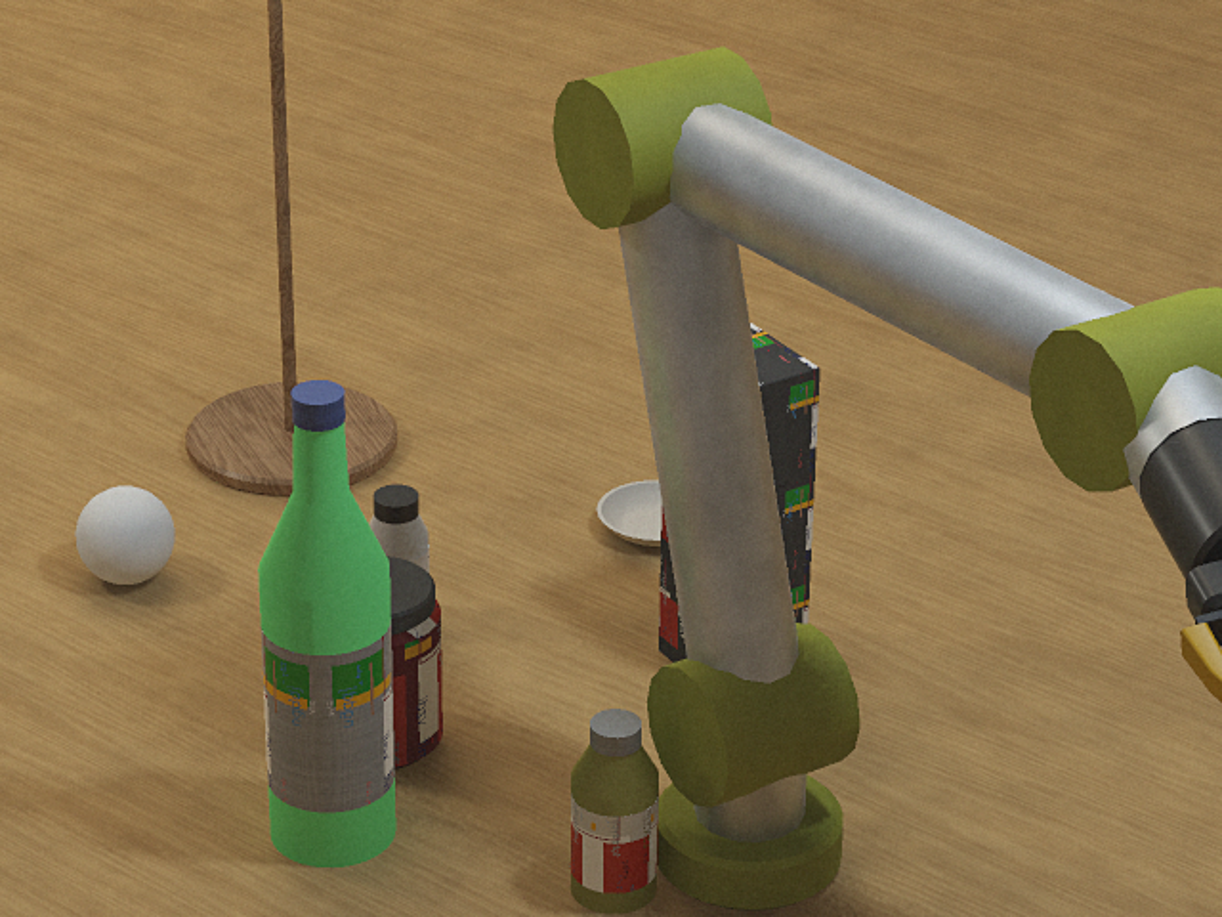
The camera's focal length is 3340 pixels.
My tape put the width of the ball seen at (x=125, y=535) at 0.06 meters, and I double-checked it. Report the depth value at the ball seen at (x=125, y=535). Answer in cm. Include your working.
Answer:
Actual size = 6.0 cm (given)
Edge pixels: (77, 534), (174, 534)
Size in the image = 174 − 77 = 97 px
Depth = focal length × actual size ÷ size in the image = 3340 × 6.0 ÷ 97 = 206.6 cm
